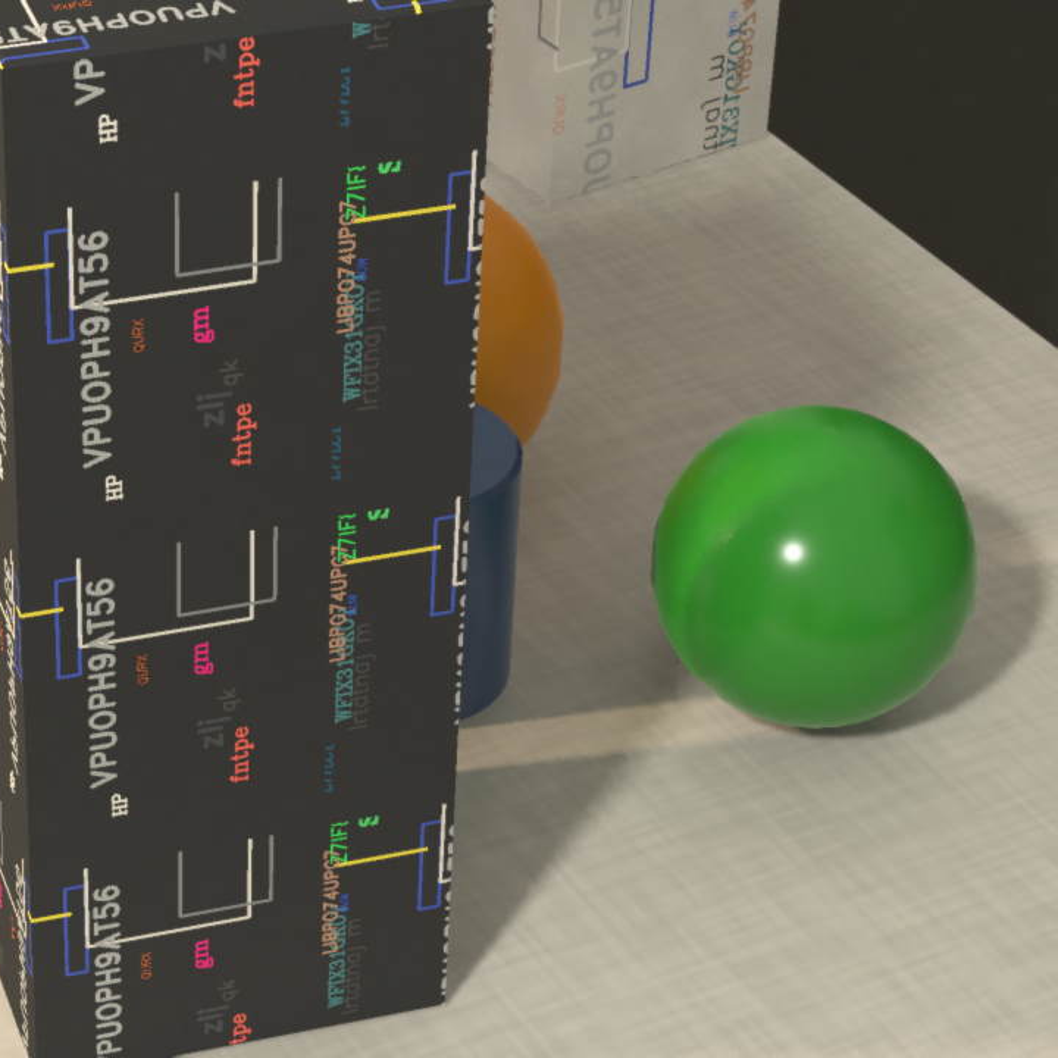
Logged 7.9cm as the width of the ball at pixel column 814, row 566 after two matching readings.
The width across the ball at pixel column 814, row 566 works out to 7.9cm.
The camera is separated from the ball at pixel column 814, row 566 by 87cm.
